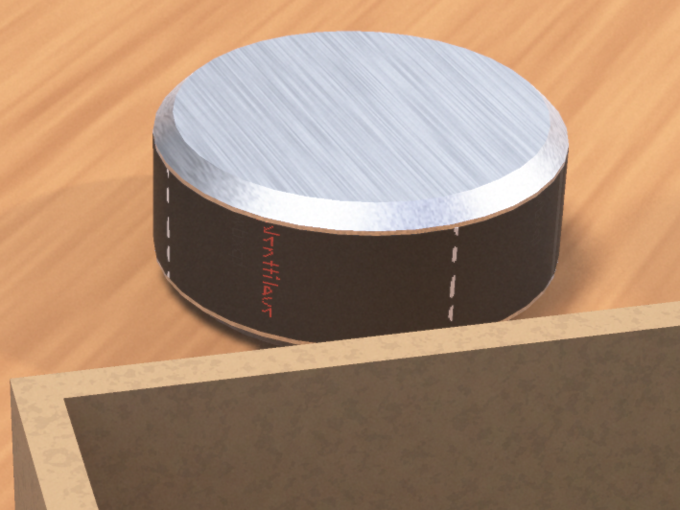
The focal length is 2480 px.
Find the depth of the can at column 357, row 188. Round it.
19 inches.
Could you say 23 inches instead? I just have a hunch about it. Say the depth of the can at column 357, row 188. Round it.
19 inches.
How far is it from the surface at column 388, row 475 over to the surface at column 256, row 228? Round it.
8 inches.
